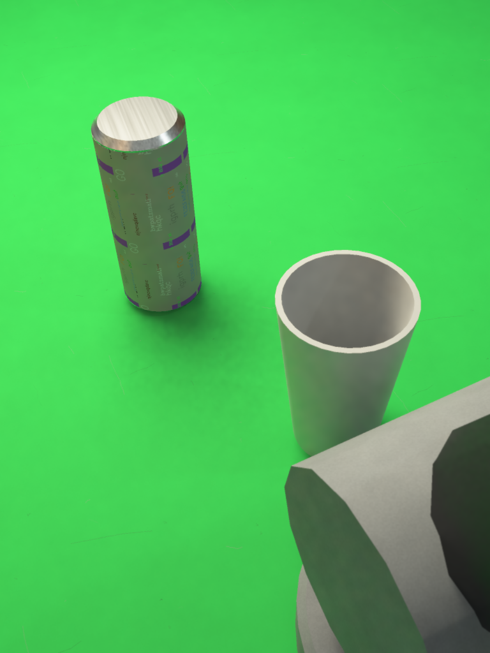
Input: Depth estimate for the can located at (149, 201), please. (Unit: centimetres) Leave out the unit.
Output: 43.2
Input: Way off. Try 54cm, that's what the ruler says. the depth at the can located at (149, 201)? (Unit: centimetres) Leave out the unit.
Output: 54
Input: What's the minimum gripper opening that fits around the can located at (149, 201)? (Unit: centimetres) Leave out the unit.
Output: 6.4
